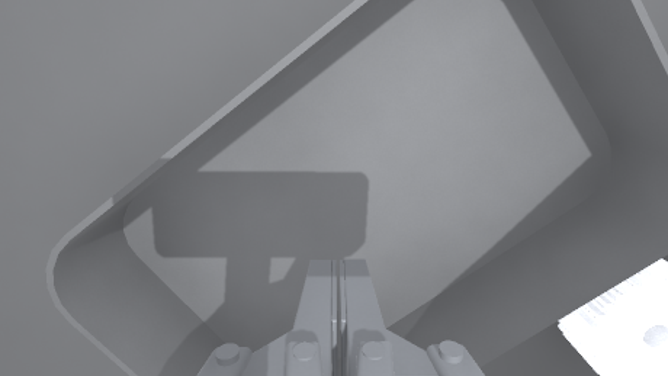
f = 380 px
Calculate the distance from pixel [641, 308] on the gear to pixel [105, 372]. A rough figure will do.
About 0.23 m apart.
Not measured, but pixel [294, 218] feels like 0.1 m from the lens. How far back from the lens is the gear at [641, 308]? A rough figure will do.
The camera is 0.15 m from the gear at [641, 308].
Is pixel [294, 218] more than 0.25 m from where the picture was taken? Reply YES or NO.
NO
